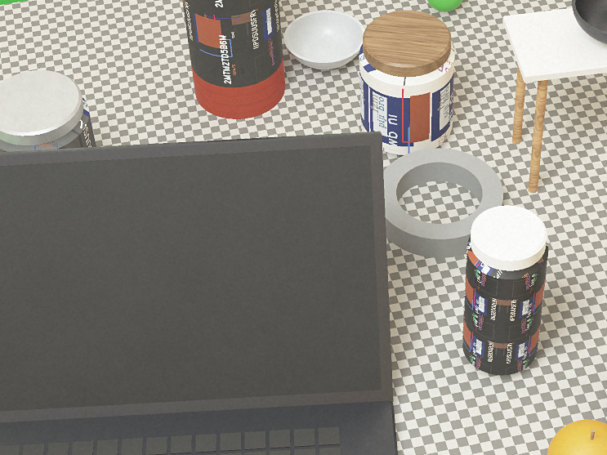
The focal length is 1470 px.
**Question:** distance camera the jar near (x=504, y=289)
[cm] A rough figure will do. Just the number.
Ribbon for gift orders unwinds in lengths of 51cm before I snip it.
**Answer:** 110

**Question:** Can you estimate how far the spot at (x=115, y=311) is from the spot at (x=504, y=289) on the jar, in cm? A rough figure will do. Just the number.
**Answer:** 30

